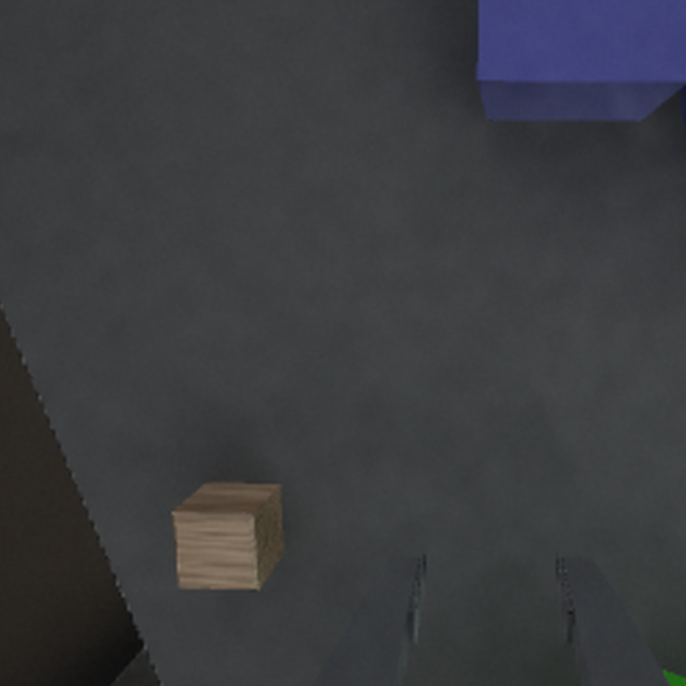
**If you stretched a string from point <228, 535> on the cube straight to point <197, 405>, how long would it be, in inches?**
Approximately 1.3 inches

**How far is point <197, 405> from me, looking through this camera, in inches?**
Approximately 6.7 inches

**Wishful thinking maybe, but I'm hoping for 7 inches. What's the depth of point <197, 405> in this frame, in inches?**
Approximately 6.7 inches

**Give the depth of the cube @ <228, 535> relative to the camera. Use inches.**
Approximately 6 inches

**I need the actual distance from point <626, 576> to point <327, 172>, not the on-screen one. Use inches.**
Approximately 4.8 inches

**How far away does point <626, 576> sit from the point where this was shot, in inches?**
Approximately 5.8 inches

